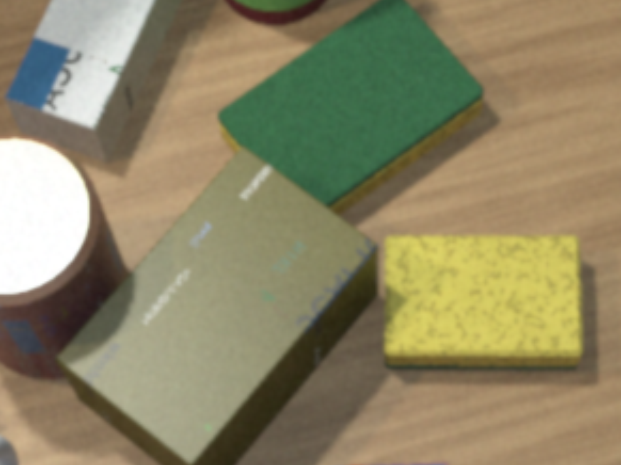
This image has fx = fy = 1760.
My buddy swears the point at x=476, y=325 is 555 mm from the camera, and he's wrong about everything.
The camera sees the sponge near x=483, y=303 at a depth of 774 mm.
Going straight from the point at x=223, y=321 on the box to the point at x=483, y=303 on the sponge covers 120 mm.
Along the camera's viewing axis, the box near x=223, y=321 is 734 mm out.
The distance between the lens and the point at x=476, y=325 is 771 mm.
